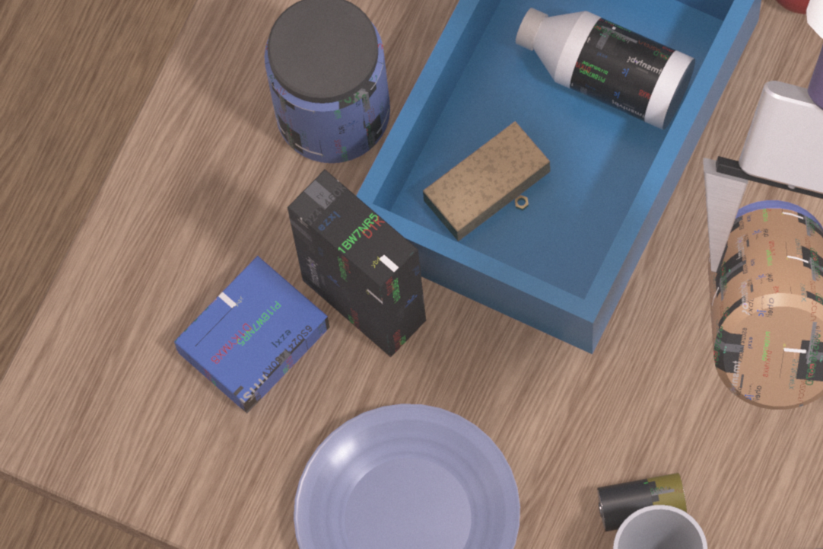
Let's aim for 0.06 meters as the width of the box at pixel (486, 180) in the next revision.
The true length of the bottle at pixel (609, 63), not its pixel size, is 0.13 meters.
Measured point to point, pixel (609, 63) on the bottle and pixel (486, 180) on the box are 0.13 meters apart.
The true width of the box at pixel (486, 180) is 0.05 meters.
